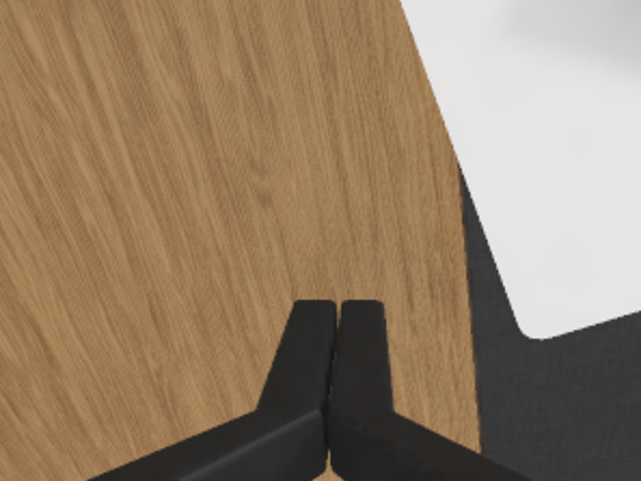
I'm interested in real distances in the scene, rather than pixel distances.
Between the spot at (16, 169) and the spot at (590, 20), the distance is 49.9 in.
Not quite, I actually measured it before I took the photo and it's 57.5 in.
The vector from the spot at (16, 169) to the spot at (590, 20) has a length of 57.5 in.
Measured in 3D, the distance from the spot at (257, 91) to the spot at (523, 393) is 41.4 in.
